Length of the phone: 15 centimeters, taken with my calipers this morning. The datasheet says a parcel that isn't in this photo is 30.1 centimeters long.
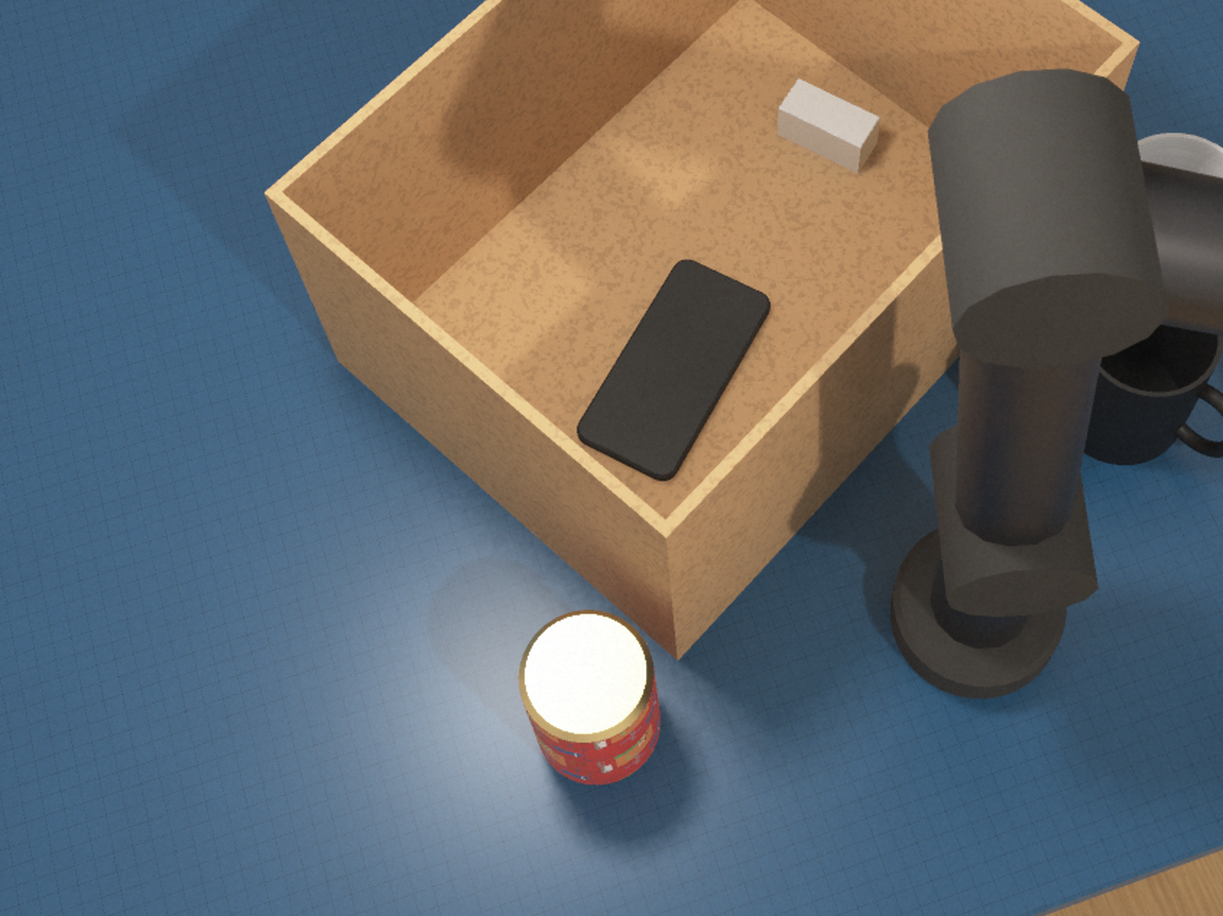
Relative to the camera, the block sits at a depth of 131.4 centimeters.
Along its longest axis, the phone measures 15 centimeters.
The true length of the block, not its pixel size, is 7 centimeters.
